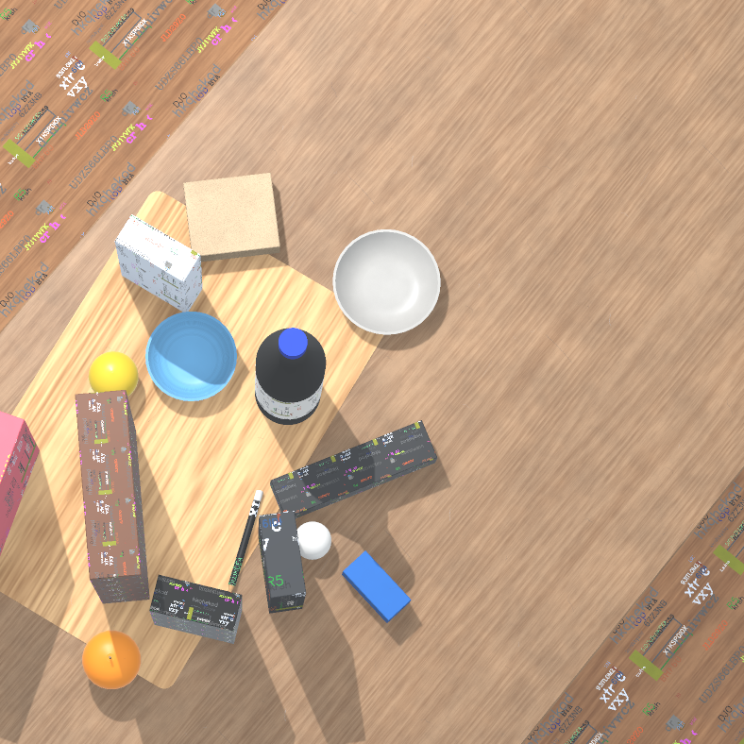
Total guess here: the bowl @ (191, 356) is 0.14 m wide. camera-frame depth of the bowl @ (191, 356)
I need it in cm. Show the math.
True span ≈ 10.4 cm
Opposite edges: (145, 356), (236, 356)
Apparent span = 236 - 145 = 91 px
Focal length ≈ 2630 px
Depth = focal length × true span / apparent span = 2630 × 10.4 / 91 = 300.6 cm
